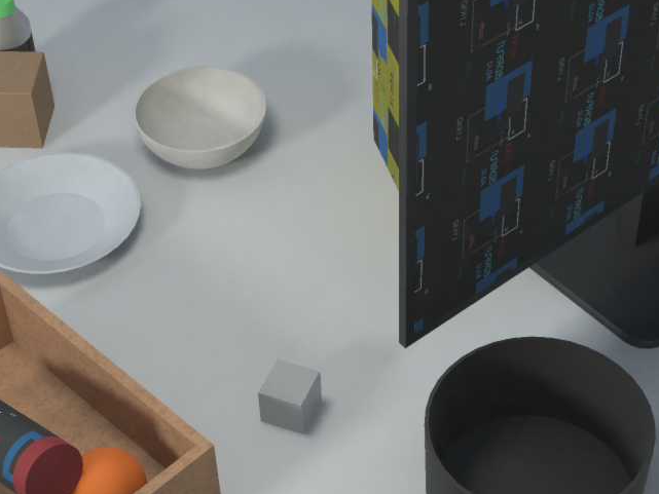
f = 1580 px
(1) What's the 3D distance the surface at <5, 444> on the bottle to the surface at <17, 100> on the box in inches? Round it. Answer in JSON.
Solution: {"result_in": 17}
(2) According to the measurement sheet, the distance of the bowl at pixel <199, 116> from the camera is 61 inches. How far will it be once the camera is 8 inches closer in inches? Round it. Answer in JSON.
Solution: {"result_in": 53}
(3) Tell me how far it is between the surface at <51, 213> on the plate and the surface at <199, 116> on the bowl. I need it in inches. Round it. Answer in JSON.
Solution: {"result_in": 7}
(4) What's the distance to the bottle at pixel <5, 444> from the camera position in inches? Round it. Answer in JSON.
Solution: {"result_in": 46}
